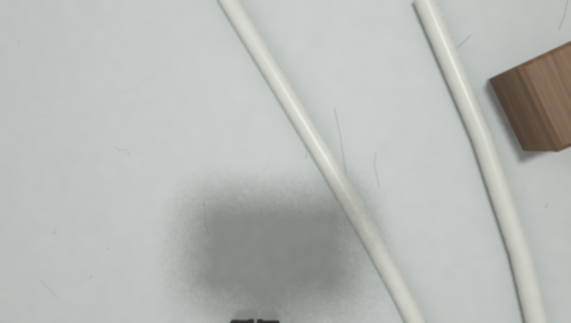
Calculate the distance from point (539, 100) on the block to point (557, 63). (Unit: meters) 0.012 m
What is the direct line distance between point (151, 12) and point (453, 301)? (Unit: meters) 0.158 m
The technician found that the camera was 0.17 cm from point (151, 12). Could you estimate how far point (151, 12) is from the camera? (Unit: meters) I think there's been a mix-up: it looks like 0.172 m, not 0.17 cm.
